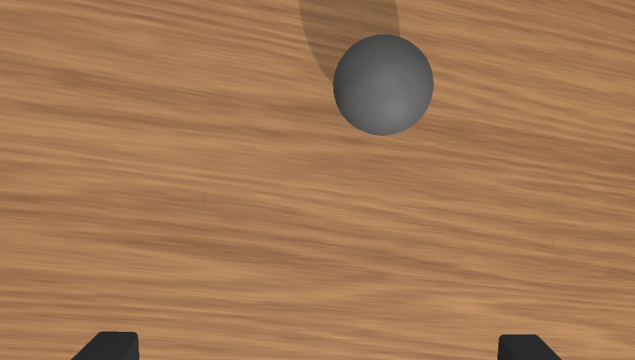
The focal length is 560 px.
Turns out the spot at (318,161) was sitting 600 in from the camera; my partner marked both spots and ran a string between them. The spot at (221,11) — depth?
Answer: 10 in
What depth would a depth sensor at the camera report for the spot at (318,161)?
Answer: About 10 in, going by the photo. Is 600 in a typo?
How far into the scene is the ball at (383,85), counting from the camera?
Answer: 9 in
